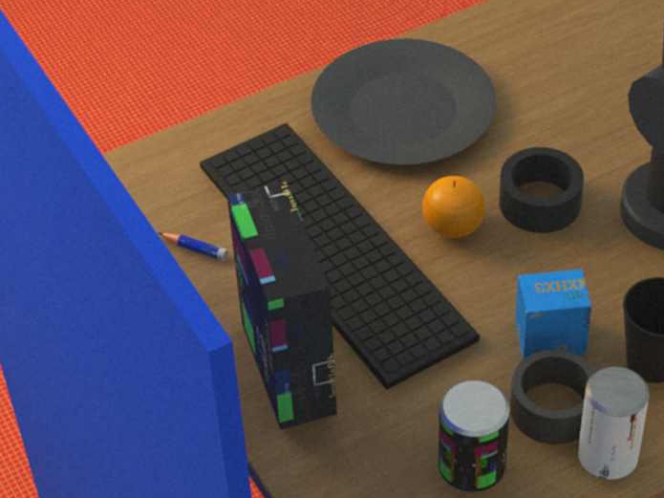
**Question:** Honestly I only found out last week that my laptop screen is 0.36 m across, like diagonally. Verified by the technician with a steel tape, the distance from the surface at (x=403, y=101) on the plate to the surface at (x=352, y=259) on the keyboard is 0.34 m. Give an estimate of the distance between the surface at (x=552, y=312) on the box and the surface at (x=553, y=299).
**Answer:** 0.02 m.

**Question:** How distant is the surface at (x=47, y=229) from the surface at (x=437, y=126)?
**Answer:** 0.82 m.

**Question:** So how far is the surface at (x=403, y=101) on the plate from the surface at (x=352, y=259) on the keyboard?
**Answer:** 0.34 m.

